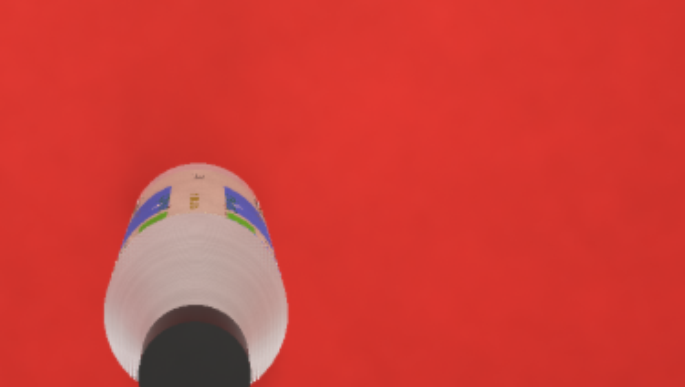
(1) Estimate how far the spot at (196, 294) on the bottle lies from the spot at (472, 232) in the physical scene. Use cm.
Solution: 18 cm
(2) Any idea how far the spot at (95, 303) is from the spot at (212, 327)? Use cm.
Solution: 16.7 cm
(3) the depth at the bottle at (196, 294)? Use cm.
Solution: 25 cm
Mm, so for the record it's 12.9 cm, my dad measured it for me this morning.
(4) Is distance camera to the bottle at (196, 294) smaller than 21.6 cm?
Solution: Yes
